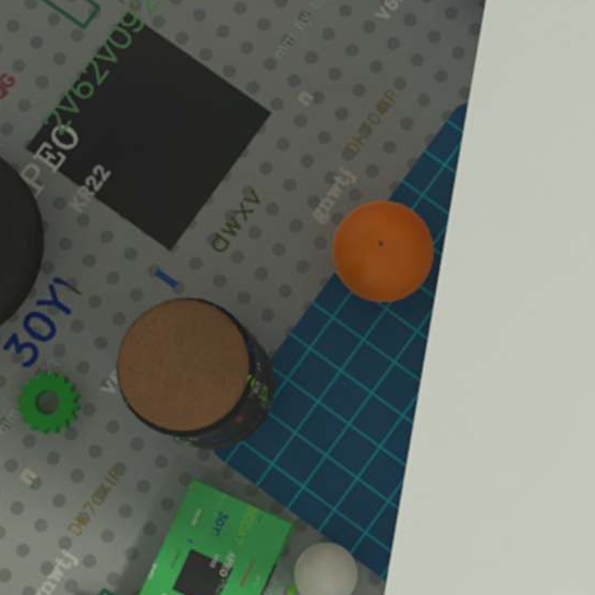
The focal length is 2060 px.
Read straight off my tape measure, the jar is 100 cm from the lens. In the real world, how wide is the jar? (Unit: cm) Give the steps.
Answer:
Depth = 100.0 cm (given)
Endpoints: (165, 435), (227, 312)
Apparent size = sqrt((227 - 165)**2 + (435 - 312)**2) = 138 px
True size = depth * apparent size / focal length = 100.0 * 138 / 2060 = 6.7 cm
